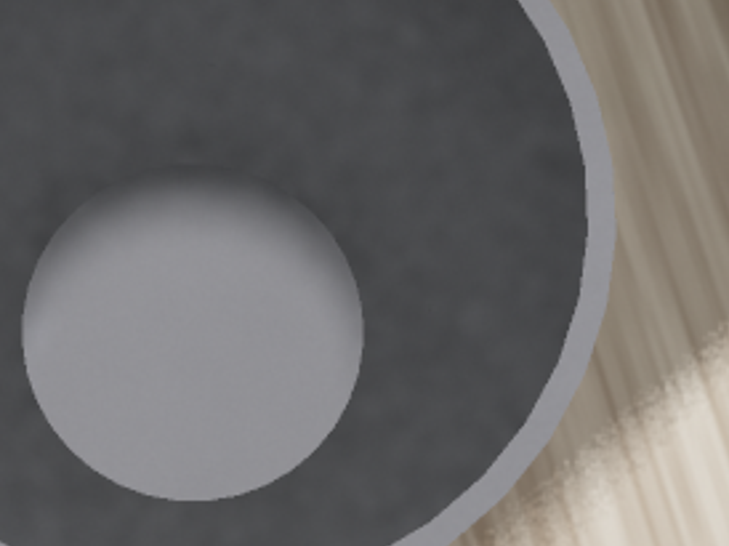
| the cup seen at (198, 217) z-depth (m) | 0.254 |
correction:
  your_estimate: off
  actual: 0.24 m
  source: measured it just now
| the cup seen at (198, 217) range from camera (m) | 0.24 |
